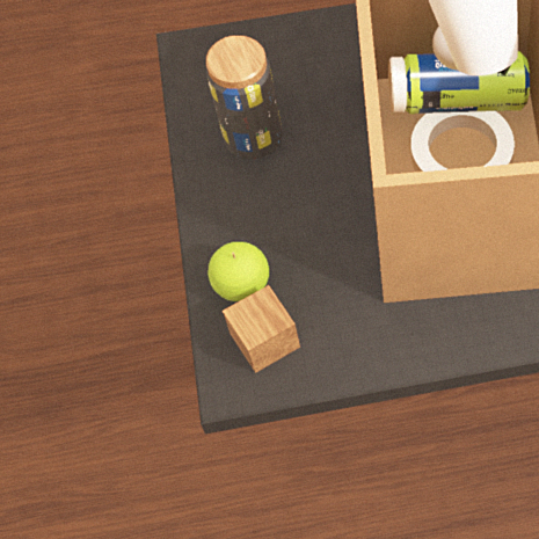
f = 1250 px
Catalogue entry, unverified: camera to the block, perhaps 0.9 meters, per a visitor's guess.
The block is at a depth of 1.2 meters.
